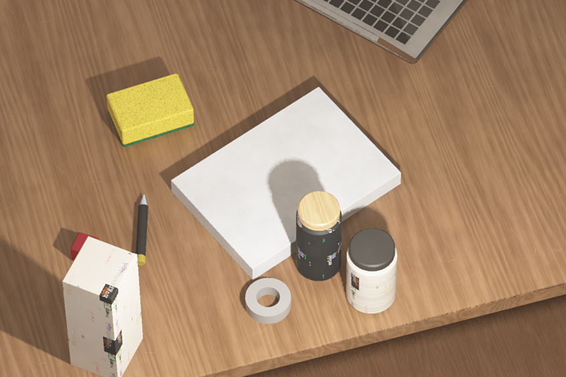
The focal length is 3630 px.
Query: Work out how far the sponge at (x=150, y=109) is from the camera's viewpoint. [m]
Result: Approximately 5.03 m
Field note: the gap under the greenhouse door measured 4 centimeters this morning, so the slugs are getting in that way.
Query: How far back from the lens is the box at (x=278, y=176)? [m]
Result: Approximately 4.99 m
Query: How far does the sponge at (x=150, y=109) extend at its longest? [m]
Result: Approximately 0.11 m
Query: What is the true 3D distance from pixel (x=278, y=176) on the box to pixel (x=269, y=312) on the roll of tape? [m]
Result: Approximately 0.21 m
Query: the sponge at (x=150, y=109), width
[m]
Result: Approximately 0.08 m
